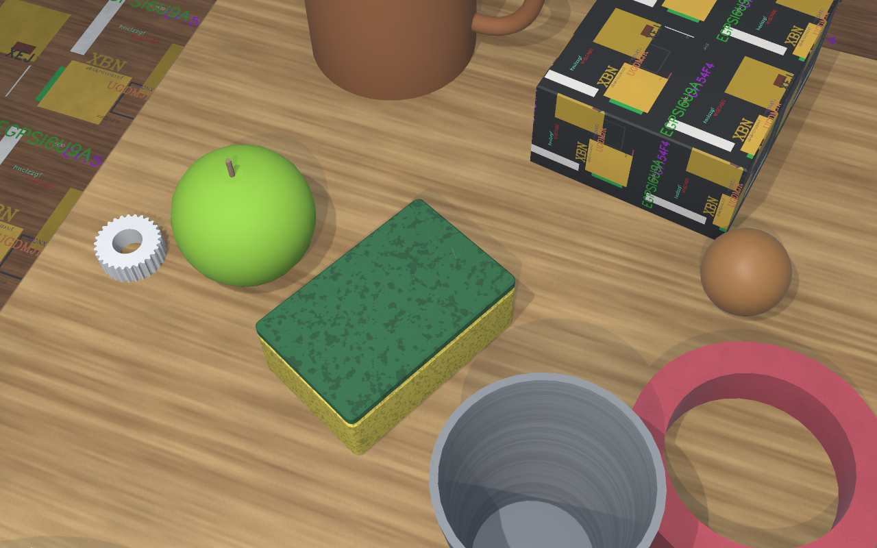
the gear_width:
31 millimeters
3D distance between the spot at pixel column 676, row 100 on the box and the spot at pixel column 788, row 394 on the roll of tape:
141 millimeters
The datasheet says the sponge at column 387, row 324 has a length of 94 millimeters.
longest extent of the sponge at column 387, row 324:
94 millimeters
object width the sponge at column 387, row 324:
65 millimeters
